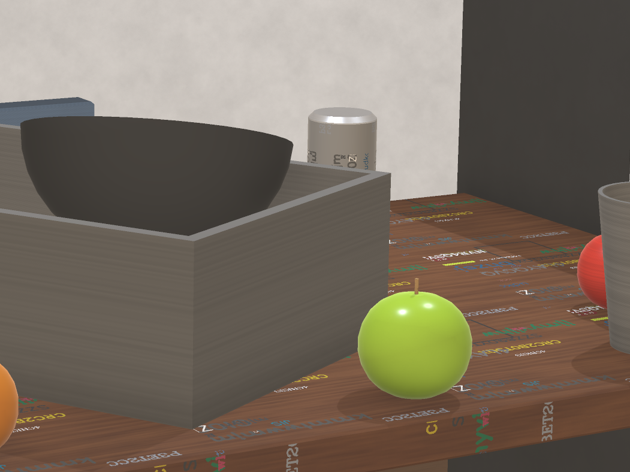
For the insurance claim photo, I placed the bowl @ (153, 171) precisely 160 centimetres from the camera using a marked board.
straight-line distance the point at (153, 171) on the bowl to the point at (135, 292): 11 centimetres.
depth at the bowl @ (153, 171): 160 centimetres.
